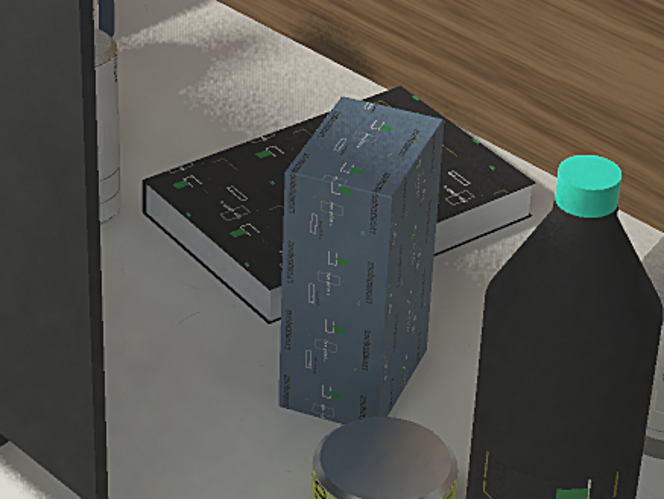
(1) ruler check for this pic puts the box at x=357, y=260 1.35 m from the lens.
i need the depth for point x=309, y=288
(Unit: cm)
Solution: Roughly 137.5 centimetres
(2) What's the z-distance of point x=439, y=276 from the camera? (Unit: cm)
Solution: Roughly 155.6 centimetres
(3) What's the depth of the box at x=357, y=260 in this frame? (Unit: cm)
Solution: 135 centimetres
